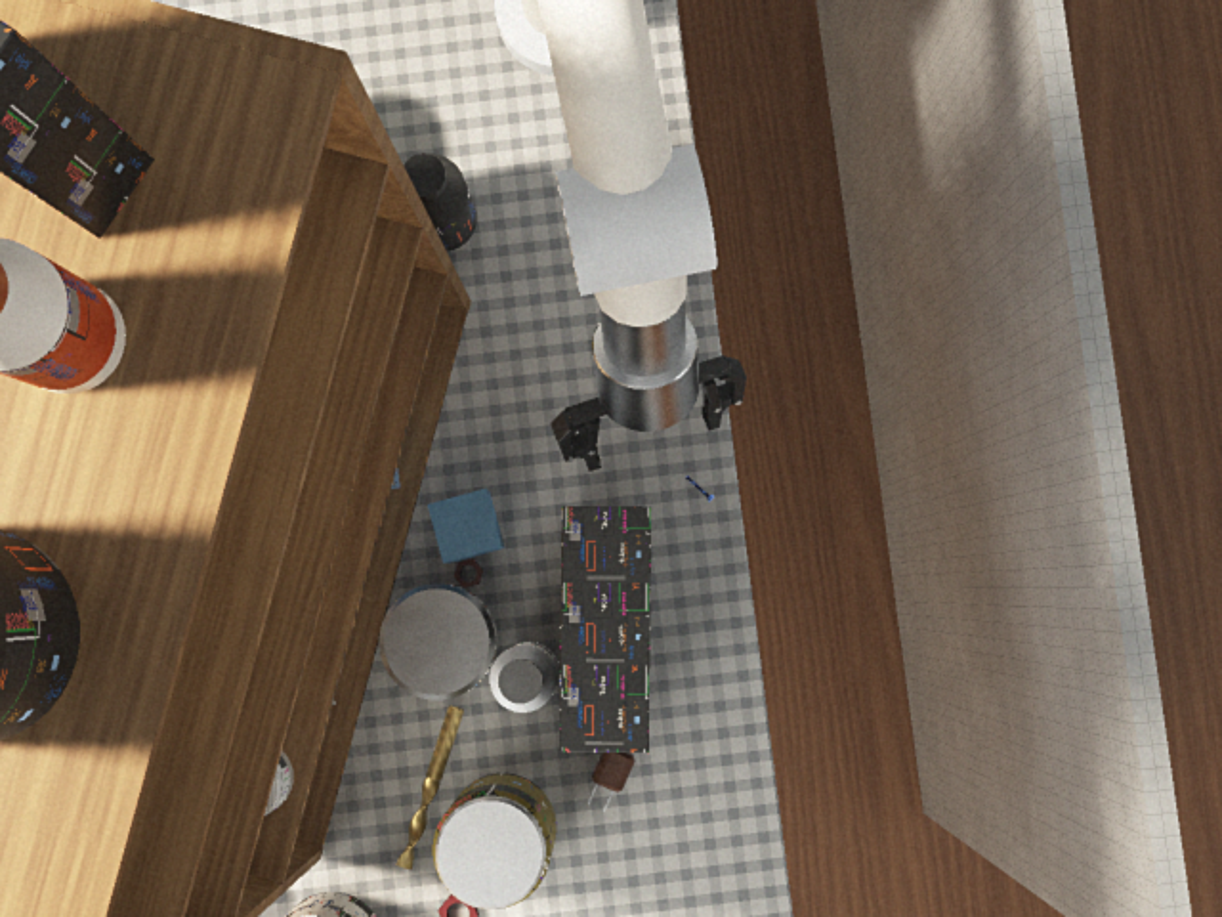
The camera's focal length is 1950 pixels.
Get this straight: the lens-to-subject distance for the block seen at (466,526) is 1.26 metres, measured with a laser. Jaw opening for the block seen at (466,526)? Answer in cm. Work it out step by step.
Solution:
Distance = 126.0 cm (from the question)
Edge pixels: (435, 534), (496, 518)
Size in pixels = √((496 − 435)² + (534 − 518)²) = 63 px
Real size = distance × size in pixels ÷ focal length = 126.0 × 63 ÷ 1950 = 4.1 cm
